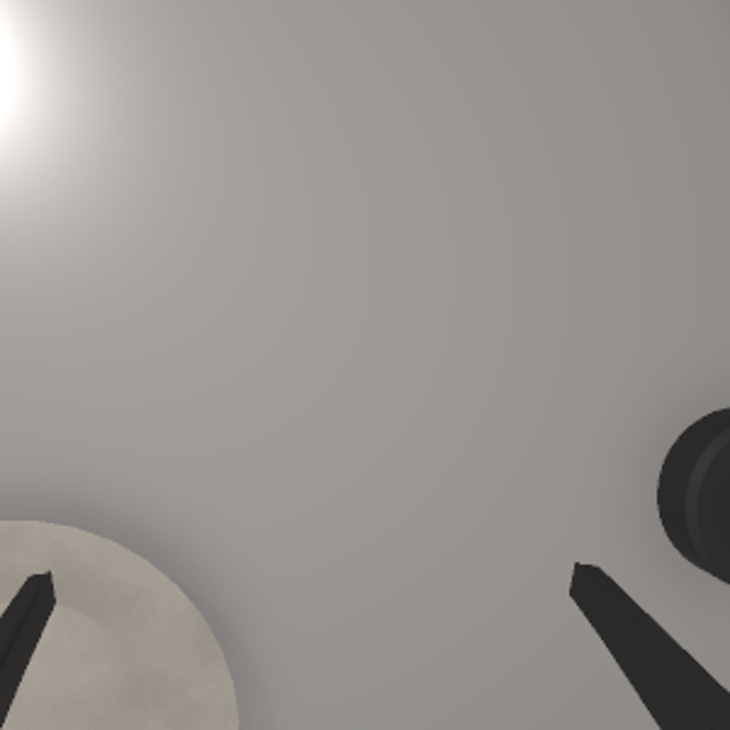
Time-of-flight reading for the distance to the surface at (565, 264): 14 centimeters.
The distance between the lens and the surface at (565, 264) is 14 centimeters.
